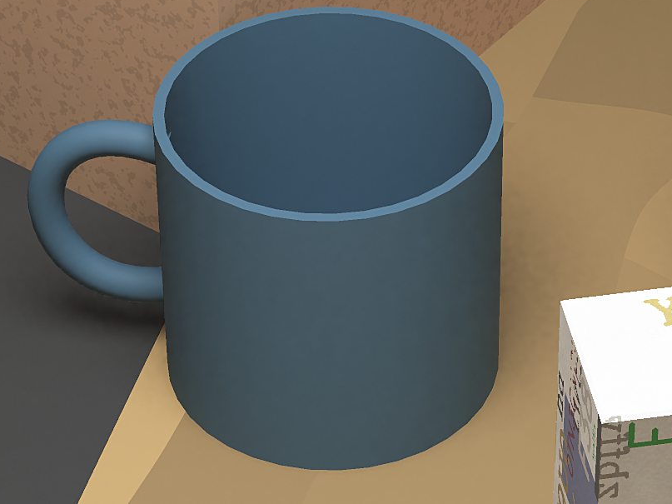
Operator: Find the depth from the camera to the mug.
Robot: 862 millimeters
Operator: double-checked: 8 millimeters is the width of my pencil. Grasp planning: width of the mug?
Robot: 127 millimeters
